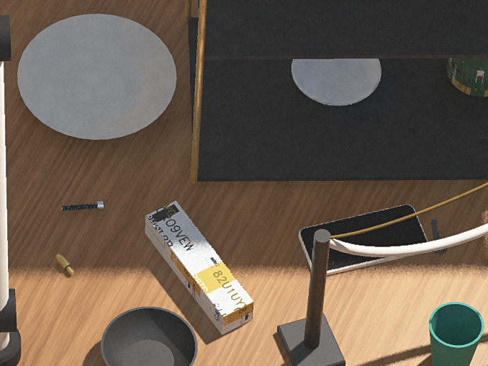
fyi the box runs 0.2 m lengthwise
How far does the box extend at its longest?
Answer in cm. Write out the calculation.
Actual size ≈ 20.0 cm, as given
There's nothing to calculate: the length is 20.0 cm.
